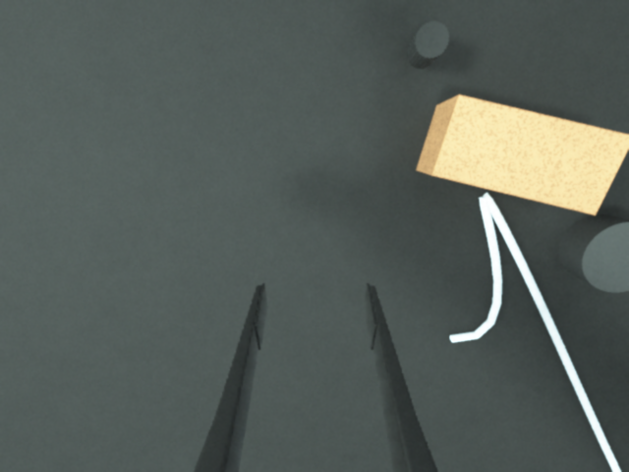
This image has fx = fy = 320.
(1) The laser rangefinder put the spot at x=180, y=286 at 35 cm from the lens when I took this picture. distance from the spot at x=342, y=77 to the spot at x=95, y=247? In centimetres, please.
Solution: 31.1 cm
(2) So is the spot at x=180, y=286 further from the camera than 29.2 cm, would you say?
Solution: Yes
